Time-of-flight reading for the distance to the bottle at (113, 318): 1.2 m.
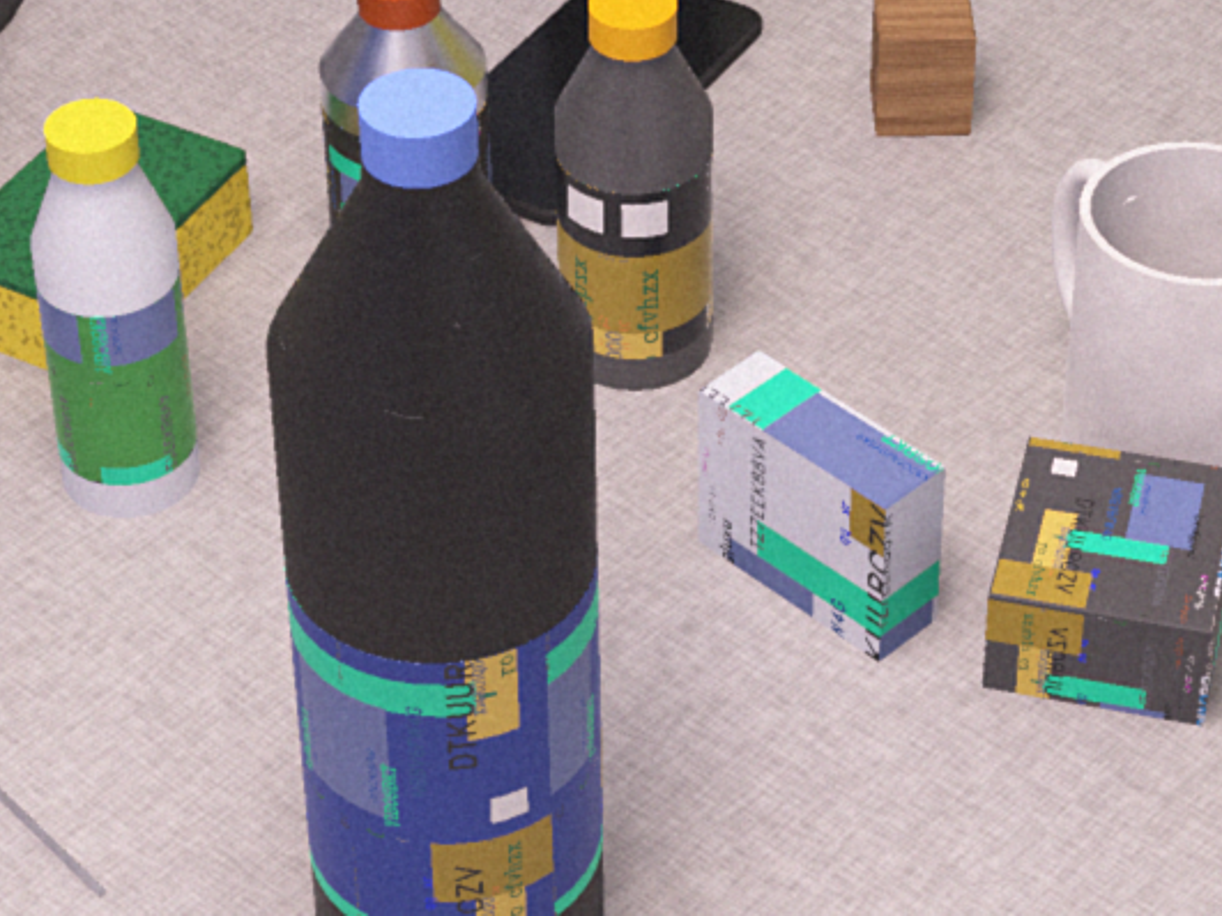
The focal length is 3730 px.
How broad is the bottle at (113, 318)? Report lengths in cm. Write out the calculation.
Depth = 120.0 cm, as given
Edges: (40, 317), (181, 299)
Apparent size = √((181 − 40)² + (317 − 299)²) = 142 px
Real size = depth × apparent size ÷ focal length = 120.0 × 142 ÷ 3730 = 4.6 cm
